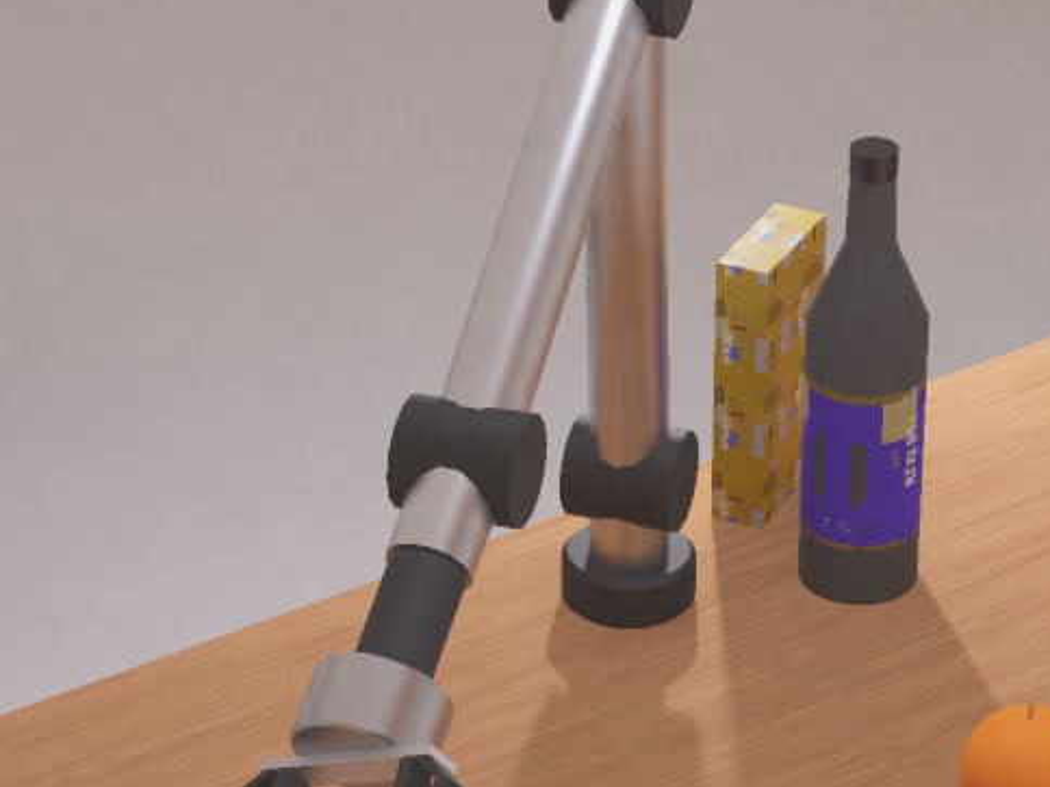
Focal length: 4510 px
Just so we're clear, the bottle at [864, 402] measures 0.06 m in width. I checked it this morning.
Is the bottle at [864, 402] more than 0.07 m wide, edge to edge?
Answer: Nope
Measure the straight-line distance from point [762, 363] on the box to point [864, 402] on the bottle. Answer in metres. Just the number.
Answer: 0.09
